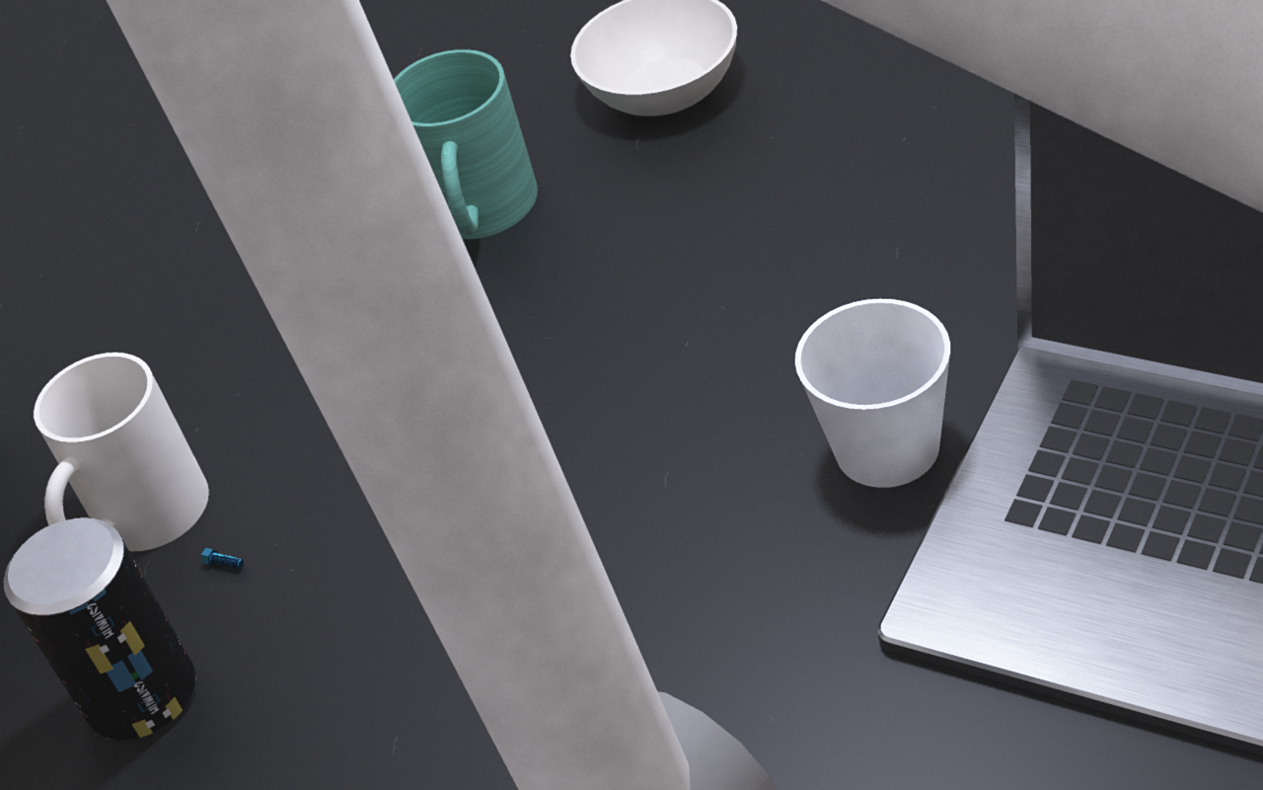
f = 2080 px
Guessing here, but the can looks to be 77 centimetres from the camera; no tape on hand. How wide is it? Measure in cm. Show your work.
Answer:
Depth: about 111.5 cm
Edge pixels: (49, 662), (154, 595)
Size in the image = sqrt((154 - 49)^2 + (662 - 595)^2) = 125 px
Actual size = depth * size in the image / focal length = 111.5 * 125 / 2080 = 6.7 cm
